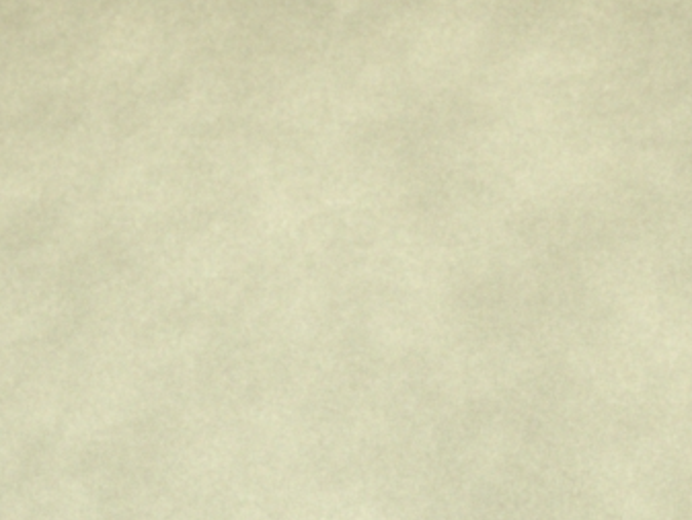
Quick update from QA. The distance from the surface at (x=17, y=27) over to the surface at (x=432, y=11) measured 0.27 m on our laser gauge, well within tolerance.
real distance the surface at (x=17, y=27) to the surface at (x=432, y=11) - 0.27 m.
